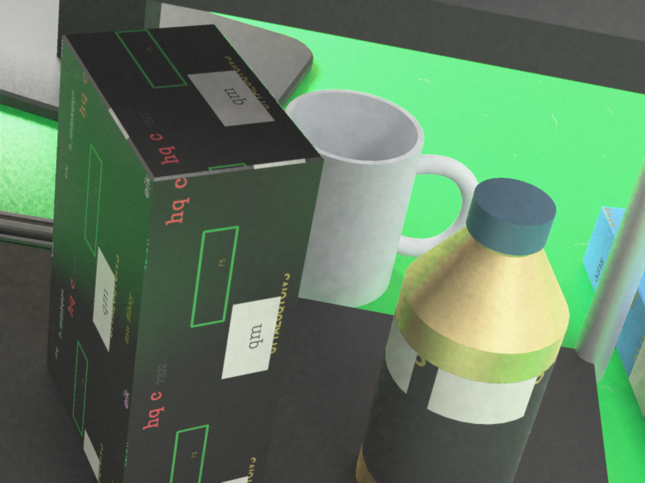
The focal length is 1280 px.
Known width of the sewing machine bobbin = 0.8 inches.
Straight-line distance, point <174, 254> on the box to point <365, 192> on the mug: 7.8 inches.
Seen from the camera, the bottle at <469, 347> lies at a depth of 17.9 inches.
